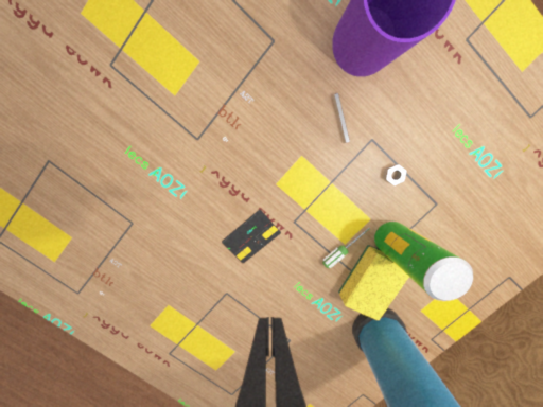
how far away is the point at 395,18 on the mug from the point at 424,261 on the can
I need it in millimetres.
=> 305 millimeters
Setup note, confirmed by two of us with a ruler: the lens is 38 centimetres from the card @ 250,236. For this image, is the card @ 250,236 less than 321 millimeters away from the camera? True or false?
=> False
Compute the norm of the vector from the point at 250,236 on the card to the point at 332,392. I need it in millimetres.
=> 364 millimeters
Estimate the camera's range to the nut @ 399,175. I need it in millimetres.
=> 351 millimeters
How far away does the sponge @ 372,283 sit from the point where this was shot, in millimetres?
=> 358 millimeters
